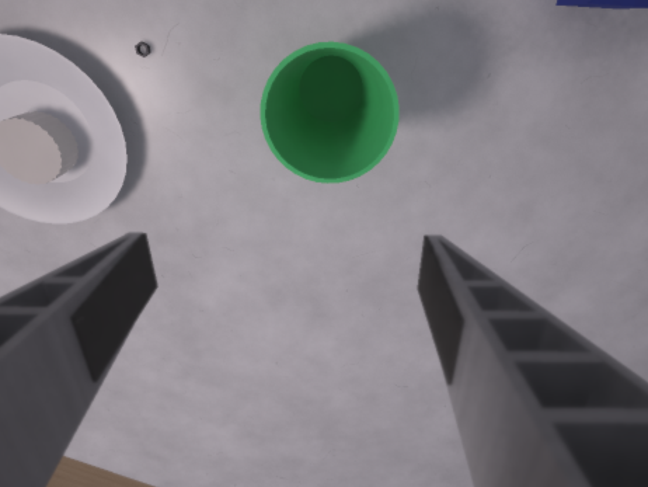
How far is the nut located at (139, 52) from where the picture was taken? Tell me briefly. Around 322 millimetres.
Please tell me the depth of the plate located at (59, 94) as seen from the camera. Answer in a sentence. It's roughly 339 millimetres from the lens.
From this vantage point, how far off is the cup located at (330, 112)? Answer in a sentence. The camera is 340 millimetres from the cup located at (330, 112).
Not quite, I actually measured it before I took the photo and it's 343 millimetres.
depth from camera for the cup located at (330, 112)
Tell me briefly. Depth: 343 millimetres.
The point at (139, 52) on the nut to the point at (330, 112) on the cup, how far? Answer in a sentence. I get 156 millimetres.
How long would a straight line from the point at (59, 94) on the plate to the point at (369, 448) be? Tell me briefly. Straight line: 526 millimetres.
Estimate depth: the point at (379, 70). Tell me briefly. Depth: 230 millimetres.
